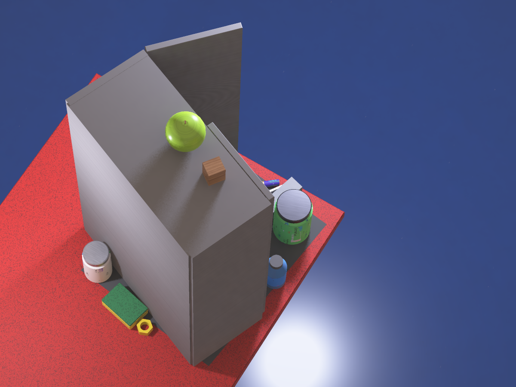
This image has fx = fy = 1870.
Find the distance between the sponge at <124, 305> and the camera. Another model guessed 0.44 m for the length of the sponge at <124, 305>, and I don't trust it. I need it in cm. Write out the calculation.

Actual size ≈ 9.6 cm
Edges: (109, 292), (140, 320)
Apparent size = √((140 - 109)² + (320 - 292)²) = 42 px
Distance = focal length · actual size / apparent size = 1870 · 9.6 / 42 = 427.4 cm
